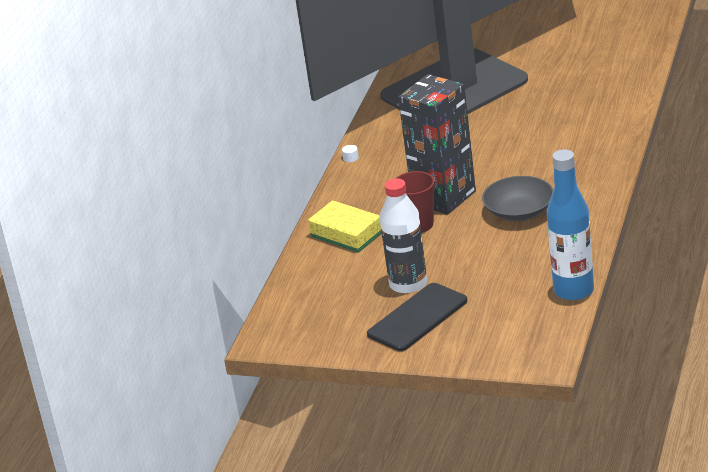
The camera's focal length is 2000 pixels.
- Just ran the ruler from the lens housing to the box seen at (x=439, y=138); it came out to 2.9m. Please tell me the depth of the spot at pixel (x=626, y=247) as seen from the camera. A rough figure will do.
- That's 3.9m.
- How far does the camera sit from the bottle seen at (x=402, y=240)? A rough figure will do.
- It's 2.8m away.
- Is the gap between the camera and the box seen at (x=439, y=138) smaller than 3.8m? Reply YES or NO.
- YES
